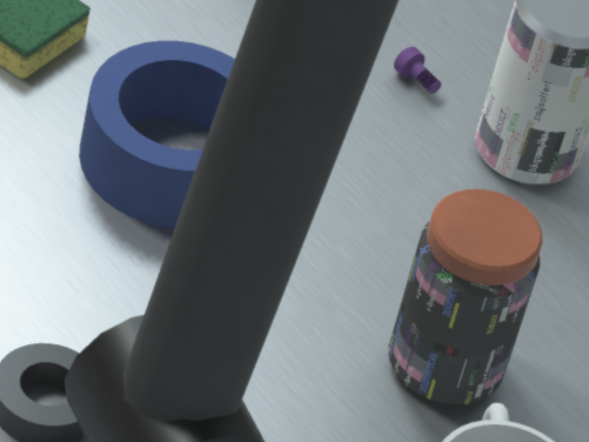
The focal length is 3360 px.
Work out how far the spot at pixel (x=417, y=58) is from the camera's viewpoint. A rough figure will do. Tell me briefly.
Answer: Depth: 2.1 m.
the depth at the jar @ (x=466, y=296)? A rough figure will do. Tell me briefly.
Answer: Maybe 1.8 m.
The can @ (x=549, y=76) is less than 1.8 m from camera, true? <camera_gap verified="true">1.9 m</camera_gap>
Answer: Nope
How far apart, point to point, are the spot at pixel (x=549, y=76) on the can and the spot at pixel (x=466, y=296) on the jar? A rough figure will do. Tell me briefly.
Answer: It comes to 0.2 m.
